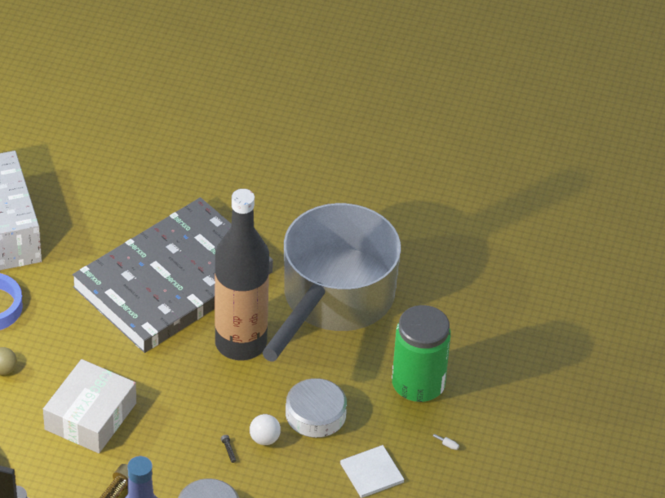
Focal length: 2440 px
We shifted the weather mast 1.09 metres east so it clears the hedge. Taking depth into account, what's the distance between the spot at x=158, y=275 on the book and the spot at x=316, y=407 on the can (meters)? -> 0.34 metres.
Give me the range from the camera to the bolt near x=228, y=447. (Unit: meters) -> 3.4 metres.
